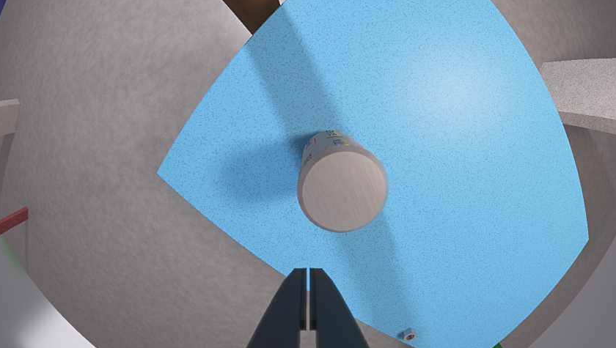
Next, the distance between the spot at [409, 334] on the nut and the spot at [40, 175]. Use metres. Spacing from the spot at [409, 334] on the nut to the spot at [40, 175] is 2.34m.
2.34m
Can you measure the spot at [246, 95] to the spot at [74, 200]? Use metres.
1.758m
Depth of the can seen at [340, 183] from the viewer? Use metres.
0.133m
